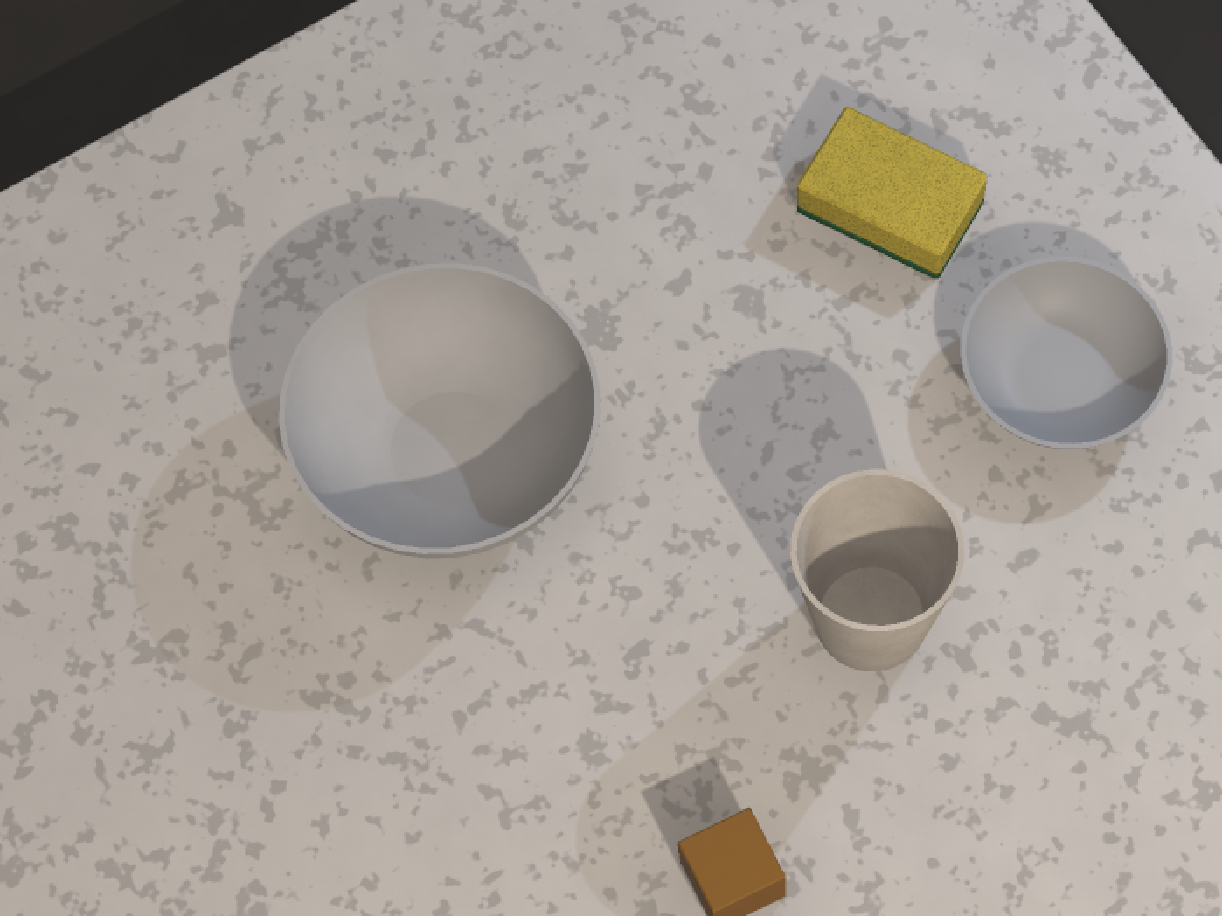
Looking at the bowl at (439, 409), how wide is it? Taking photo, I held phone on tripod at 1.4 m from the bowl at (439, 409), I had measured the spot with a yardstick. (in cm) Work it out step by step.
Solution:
Depth ≈ 140.0 cm (as stated)
Edges: (280, 410), (598, 410)
Span in pixels = 598 - 280 = 318 px
Focal length ≈ 2680 px
Physical span = depth · span in pixels / focal length = 140.0 · 318 / 2680 = 16.6 cm
